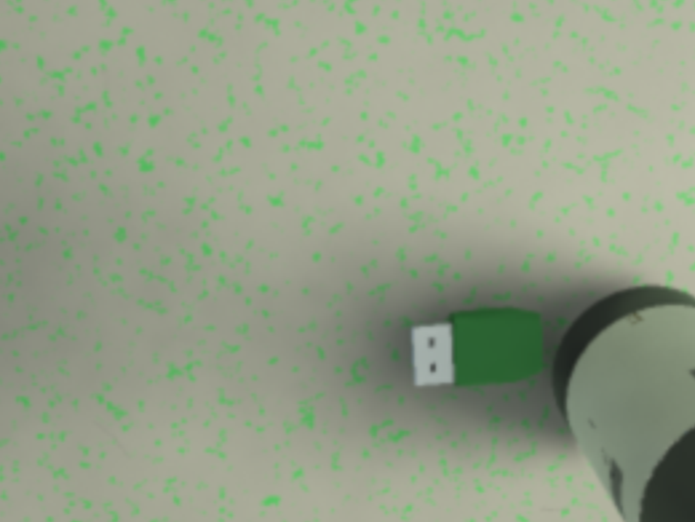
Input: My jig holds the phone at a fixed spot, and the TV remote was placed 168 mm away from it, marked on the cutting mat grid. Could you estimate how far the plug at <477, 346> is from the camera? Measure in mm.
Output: 246 mm
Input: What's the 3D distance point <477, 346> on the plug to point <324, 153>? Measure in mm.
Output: 55 mm
